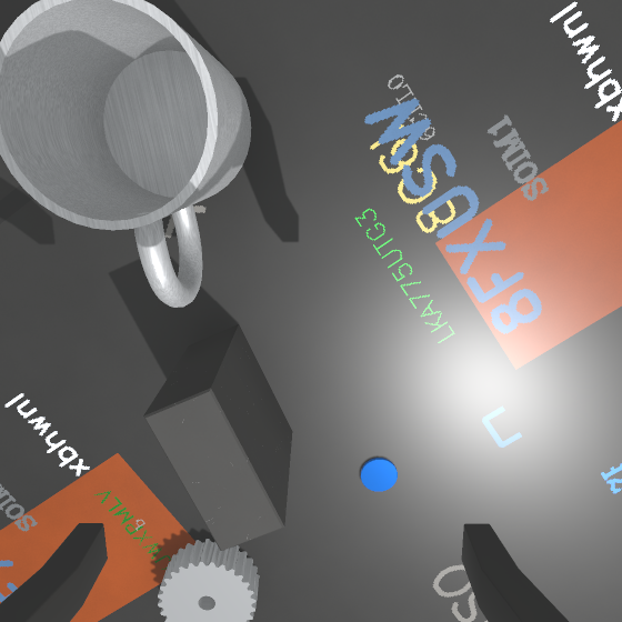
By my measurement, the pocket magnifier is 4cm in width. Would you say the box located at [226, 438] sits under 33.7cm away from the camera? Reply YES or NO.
YES
